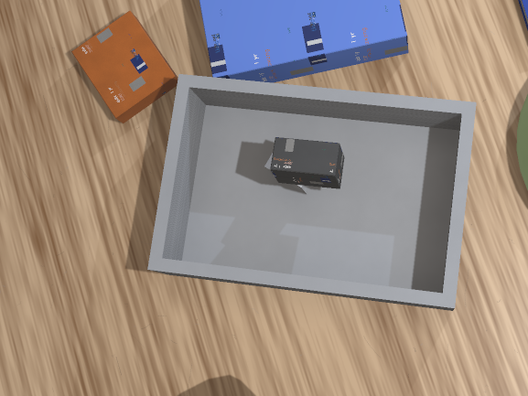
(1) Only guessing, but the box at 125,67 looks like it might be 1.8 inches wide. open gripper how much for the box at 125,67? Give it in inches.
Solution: 3.2 inches
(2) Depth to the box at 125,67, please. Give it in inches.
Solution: 38.9 inches
